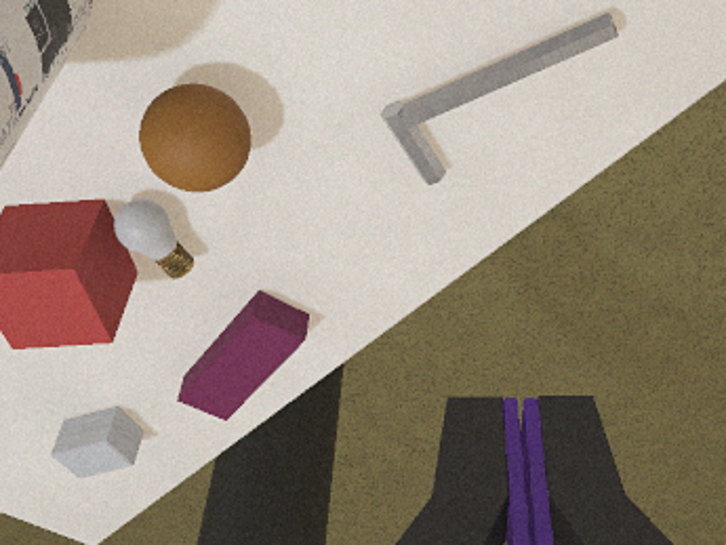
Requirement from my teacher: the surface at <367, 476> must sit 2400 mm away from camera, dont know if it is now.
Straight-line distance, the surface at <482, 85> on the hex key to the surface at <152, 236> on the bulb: 135 mm.
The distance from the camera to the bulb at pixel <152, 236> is 331 mm.
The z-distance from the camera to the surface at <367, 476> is 2030 mm.
